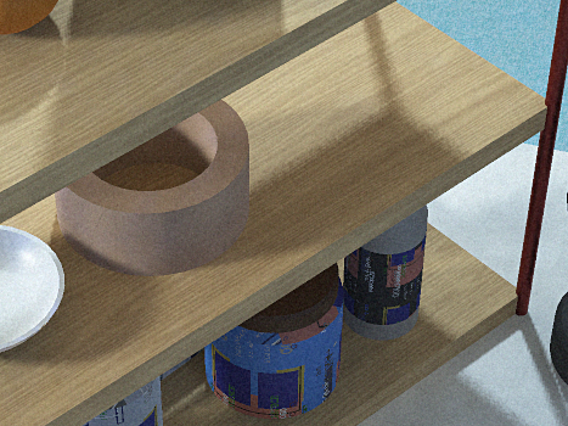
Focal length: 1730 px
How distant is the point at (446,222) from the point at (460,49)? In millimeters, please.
188 mm

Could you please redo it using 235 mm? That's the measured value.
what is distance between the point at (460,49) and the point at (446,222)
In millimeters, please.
235 mm

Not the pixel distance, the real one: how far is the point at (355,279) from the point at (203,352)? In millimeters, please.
140 mm

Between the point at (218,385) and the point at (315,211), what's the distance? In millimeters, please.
199 mm

